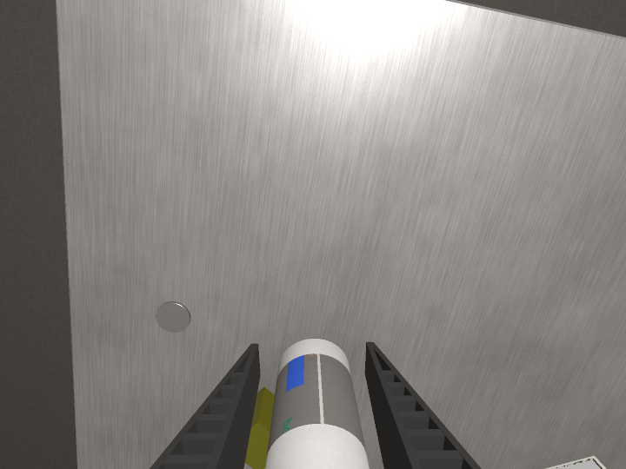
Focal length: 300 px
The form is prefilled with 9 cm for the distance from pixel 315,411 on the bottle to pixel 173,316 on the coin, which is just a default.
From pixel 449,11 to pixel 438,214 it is 9.9 cm.
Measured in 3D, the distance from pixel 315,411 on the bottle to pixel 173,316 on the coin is 10.2 cm.
